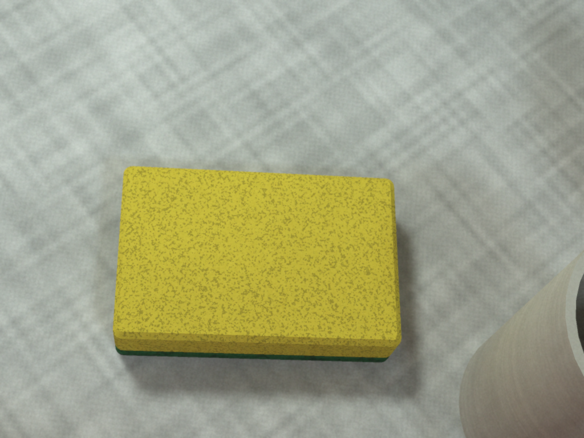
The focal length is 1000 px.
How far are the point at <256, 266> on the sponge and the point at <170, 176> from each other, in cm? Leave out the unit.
4.8
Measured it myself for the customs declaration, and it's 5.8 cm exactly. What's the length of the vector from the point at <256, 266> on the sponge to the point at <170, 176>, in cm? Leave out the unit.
5.8
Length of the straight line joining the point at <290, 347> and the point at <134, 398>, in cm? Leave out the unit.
7.3
